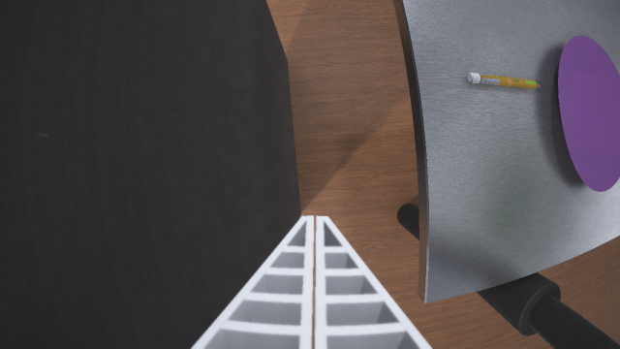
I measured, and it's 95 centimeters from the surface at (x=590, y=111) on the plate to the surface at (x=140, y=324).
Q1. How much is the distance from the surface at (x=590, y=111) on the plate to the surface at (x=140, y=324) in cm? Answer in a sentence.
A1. I get 95 centimeters.

